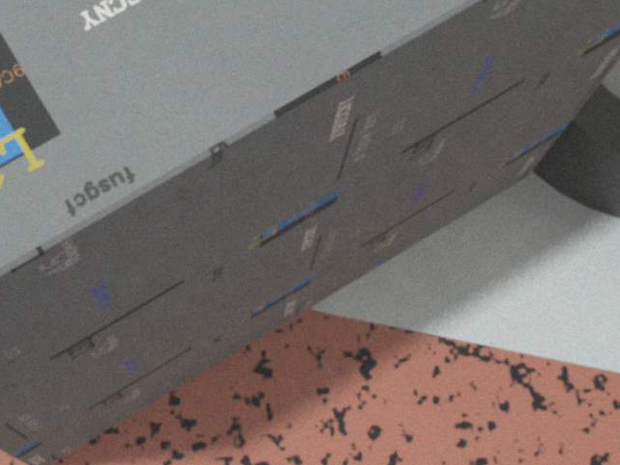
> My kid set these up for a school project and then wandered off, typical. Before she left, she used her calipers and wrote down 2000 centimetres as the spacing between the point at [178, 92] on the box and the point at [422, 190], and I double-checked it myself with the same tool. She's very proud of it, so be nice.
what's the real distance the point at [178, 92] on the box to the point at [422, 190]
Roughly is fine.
Roughly 14 centimetres. The 2000 centimetres figure must have the wrong number or unit.
